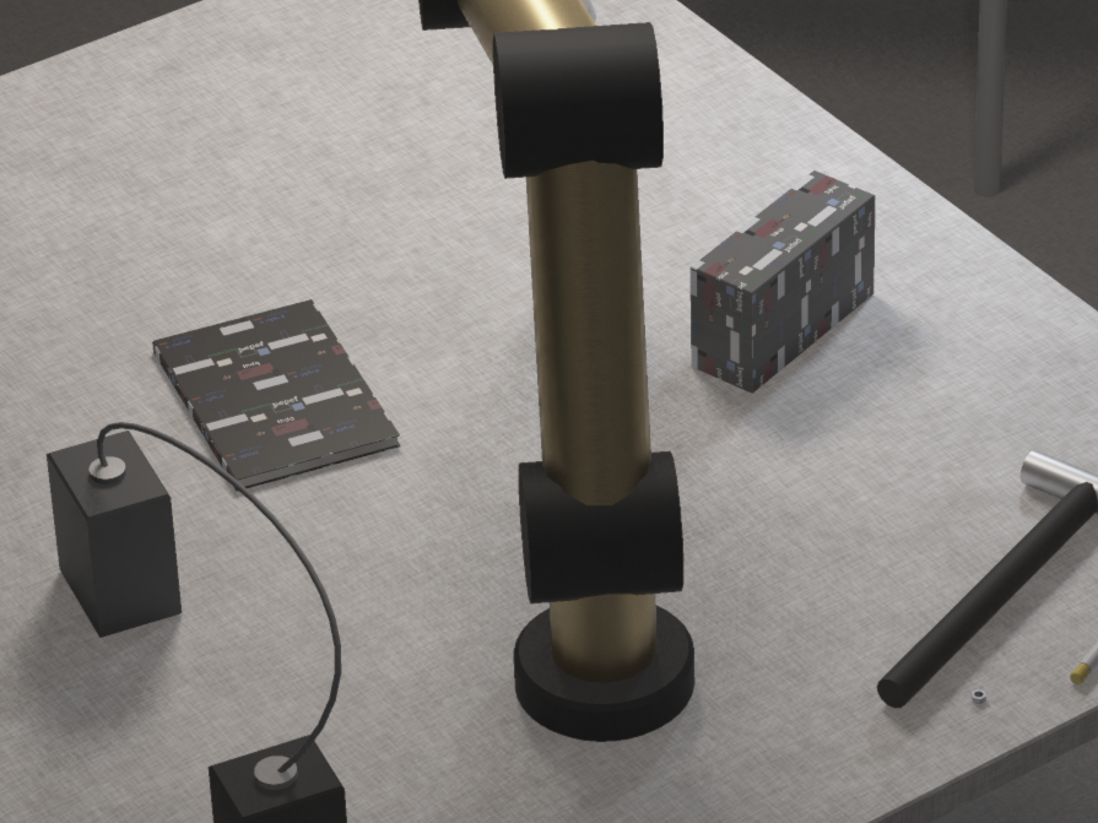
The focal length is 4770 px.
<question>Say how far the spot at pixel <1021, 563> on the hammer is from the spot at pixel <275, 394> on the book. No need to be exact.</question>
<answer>approximately 0.6 m</answer>
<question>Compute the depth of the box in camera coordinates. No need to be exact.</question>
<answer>approximately 3.6 m</answer>
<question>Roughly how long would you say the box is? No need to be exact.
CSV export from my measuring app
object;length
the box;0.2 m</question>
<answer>0.2 m</answer>
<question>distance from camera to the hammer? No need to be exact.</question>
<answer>approximately 3.7 m</answer>
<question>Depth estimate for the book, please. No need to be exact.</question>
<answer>approximately 3.9 m</answer>
